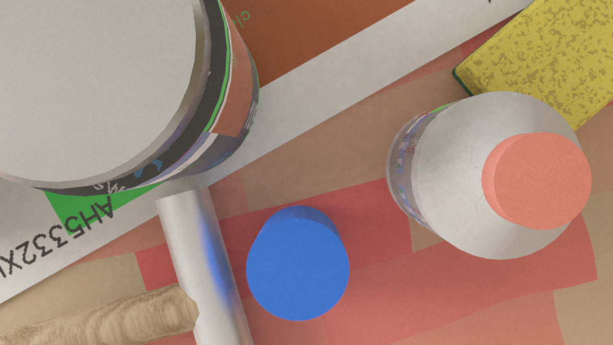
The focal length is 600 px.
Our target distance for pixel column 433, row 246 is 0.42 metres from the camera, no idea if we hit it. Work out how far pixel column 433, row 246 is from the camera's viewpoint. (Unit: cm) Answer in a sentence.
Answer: Along the camera's viewing axis, pixel column 433, row 246 is 31.1 centimetres out.
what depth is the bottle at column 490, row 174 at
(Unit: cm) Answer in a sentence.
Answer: The z-distance from the camera to the bottle at column 490, row 174 is 18.6 centimetres.
